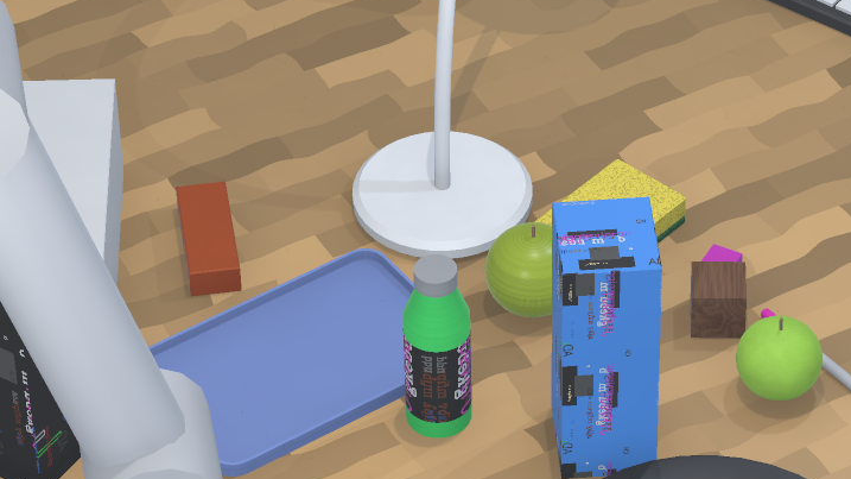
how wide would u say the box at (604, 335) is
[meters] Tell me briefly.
Something like 0.07 m.
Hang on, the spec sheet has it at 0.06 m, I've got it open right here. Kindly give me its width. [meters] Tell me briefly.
0.06 m
